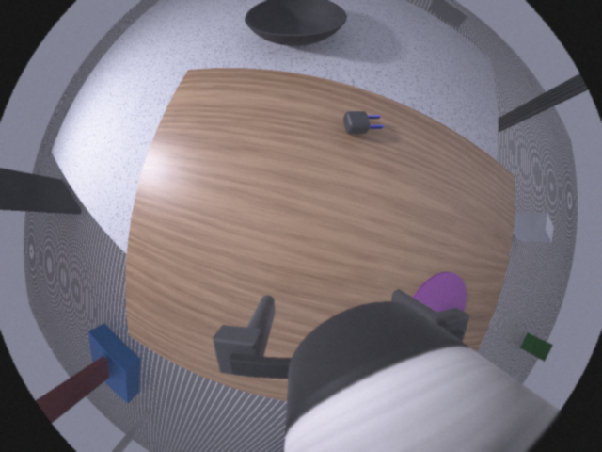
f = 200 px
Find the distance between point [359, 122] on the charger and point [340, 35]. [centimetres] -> 18.9
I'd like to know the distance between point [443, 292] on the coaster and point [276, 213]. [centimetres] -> 22.2
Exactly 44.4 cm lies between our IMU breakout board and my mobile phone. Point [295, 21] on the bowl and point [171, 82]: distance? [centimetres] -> 21.5
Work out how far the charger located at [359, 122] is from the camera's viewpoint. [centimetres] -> 17.4
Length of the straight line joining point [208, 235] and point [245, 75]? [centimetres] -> 20.4
